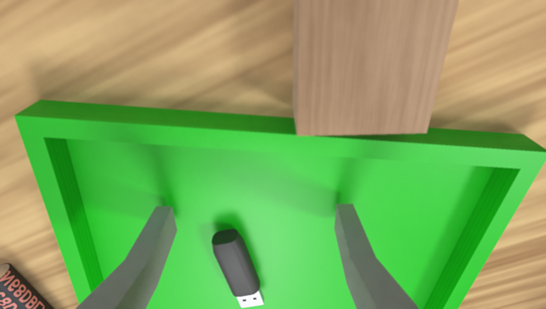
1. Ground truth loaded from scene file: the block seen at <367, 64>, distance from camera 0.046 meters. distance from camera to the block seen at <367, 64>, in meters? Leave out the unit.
0.046
